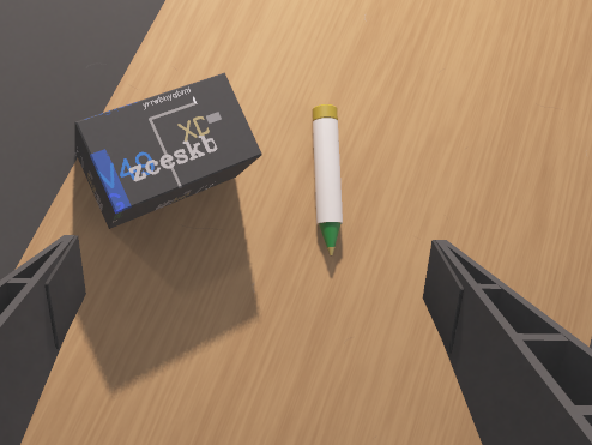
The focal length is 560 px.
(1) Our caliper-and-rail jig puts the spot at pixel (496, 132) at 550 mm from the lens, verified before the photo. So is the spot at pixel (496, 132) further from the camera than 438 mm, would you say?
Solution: yes
